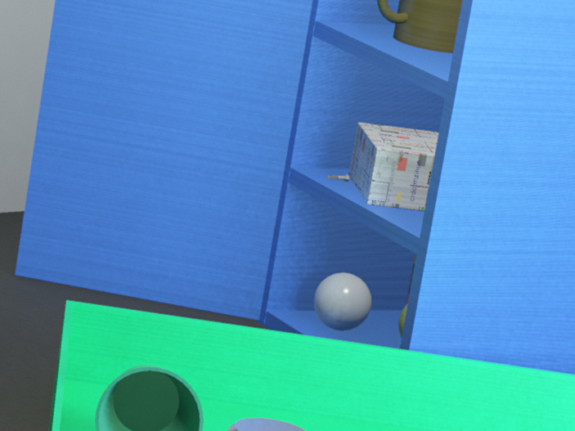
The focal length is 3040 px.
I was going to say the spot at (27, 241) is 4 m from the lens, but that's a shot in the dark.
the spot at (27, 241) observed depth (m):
3.03
